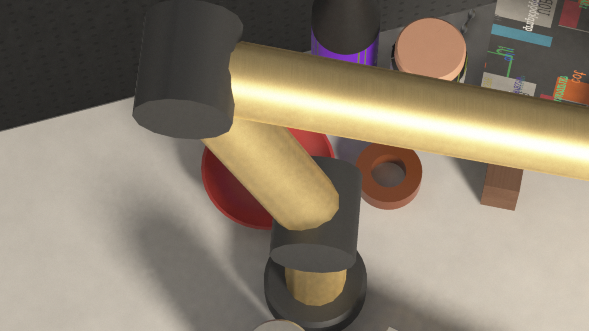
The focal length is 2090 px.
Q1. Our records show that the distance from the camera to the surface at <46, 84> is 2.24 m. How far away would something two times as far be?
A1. That would be 4.48 m.

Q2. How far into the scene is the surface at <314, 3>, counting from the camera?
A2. It's 1.61 m away.

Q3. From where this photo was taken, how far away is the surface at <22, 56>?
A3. Depth: 2.16 m.

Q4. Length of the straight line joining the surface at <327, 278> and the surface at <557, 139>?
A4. It comes to 0.29 m.

